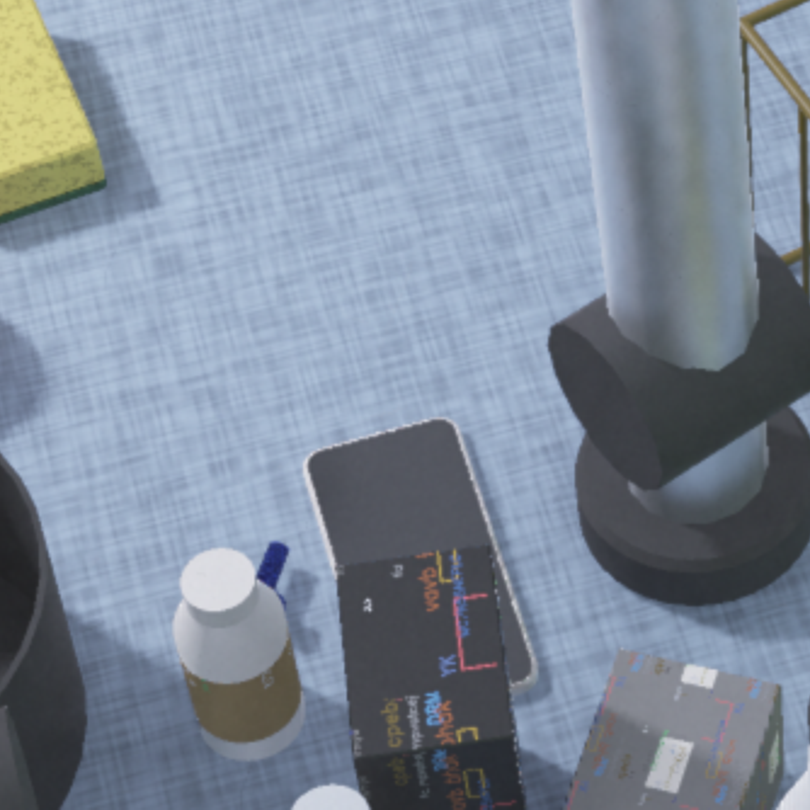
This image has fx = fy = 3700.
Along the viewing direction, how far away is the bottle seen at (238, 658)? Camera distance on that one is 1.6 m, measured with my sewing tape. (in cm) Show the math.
Distance from the camera = 160.0 cm (given)
So the depth is 160.0 cm.
